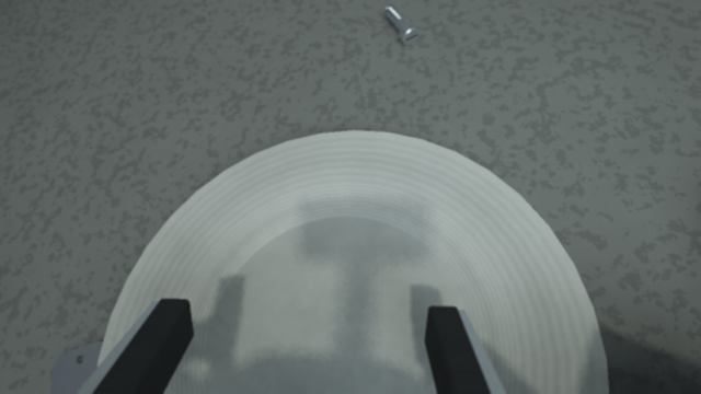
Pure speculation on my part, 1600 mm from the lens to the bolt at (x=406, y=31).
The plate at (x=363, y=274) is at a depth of 181 mm.
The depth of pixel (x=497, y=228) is 172 mm.
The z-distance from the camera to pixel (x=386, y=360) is 163 mm.
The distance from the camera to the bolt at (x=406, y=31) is 237 mm.
